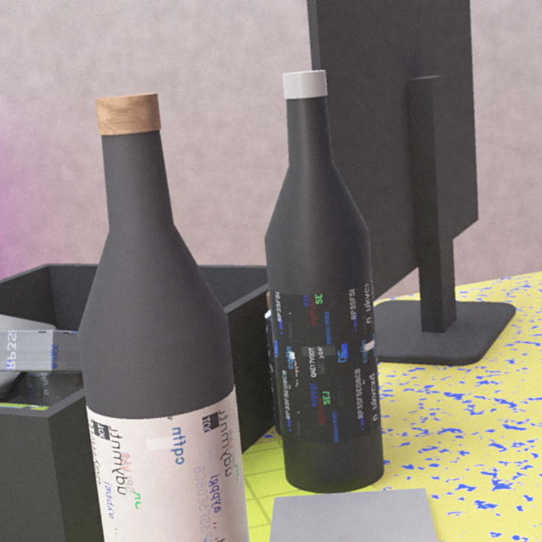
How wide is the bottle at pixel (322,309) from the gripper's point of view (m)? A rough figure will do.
0.07 metres
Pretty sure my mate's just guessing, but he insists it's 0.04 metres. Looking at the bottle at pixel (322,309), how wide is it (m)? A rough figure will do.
0.07 metres
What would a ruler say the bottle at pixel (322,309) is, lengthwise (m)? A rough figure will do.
0.3 metres
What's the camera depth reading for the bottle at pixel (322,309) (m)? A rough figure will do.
0.7 metres
